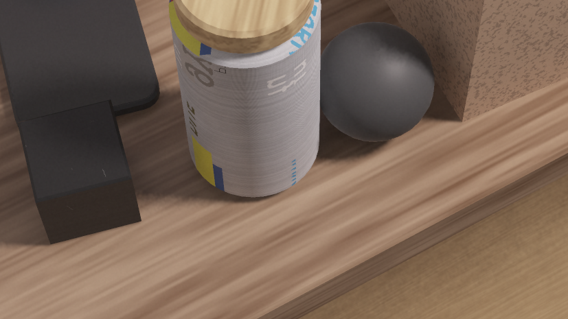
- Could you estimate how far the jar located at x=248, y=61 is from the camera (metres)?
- 0.581 metres
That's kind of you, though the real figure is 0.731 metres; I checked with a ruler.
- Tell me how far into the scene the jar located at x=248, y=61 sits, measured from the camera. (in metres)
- 0.731 metres
